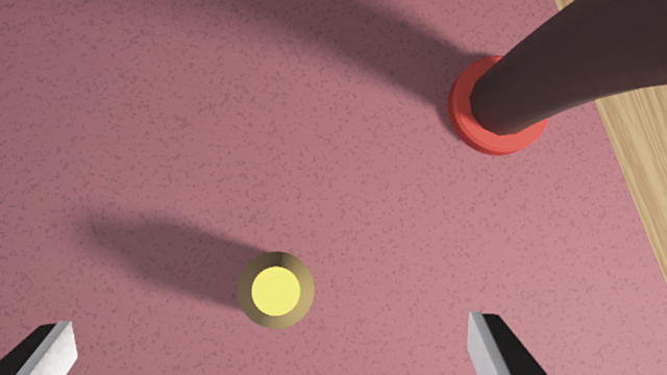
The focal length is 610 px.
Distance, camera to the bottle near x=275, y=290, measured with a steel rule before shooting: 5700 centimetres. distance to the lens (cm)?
I think there's been a mix-up: it looks like 38.3 centimetres, not 5700 centimetres.
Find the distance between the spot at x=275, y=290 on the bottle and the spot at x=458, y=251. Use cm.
roughly 21.6 centimetres
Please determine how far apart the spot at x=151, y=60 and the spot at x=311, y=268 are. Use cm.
roughly 23.2 centimetres
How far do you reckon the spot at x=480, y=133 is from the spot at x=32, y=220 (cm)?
roughly 39.2 centimetres
